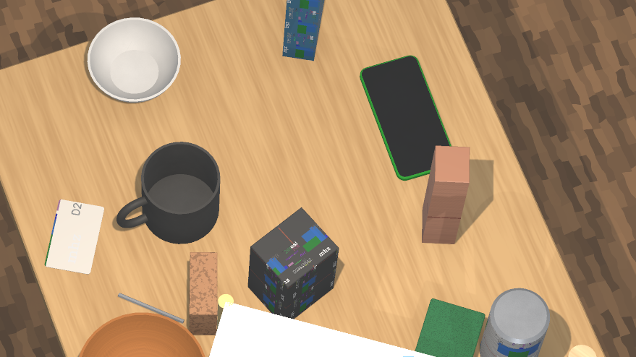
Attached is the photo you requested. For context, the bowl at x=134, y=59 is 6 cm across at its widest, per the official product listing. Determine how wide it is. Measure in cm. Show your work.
Real size = 6.0 cm (given)
No estimate is needed, so the answer is 6.0 cm.
